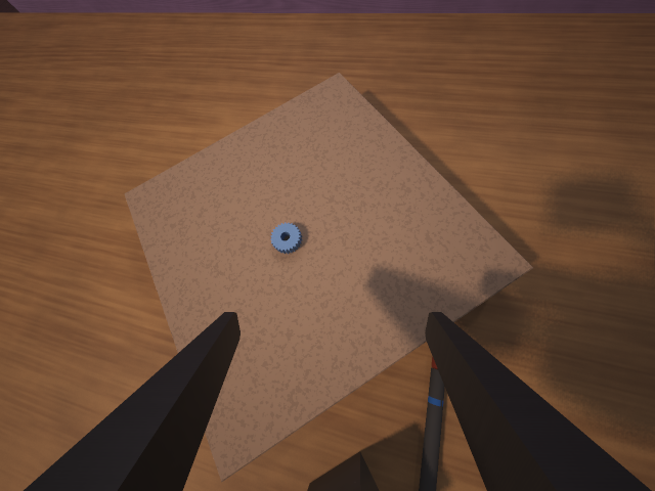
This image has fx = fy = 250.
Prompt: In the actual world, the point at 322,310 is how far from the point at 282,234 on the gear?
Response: Around 62 mm.

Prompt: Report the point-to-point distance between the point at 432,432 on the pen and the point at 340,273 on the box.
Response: About 123 mm.

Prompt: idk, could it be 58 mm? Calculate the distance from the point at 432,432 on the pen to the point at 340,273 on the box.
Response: 123 mm or so.

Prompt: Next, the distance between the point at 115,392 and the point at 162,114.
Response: 314 mm or so.

